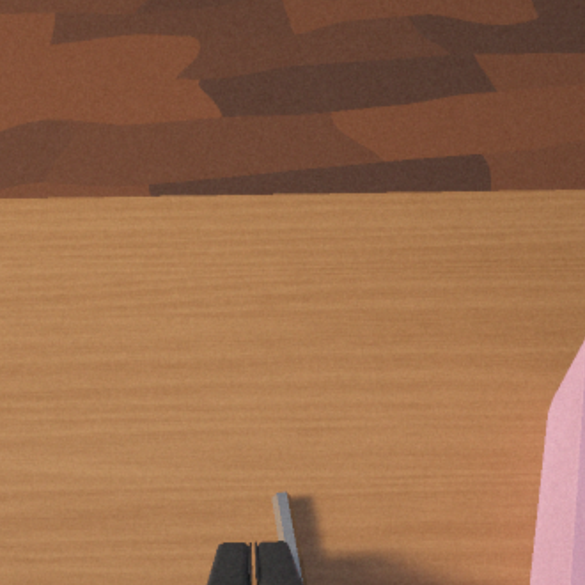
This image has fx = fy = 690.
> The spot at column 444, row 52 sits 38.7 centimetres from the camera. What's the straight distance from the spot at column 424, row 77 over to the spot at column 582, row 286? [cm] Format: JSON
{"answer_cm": 15.7}
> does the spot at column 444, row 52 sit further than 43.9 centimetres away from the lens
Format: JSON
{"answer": false}
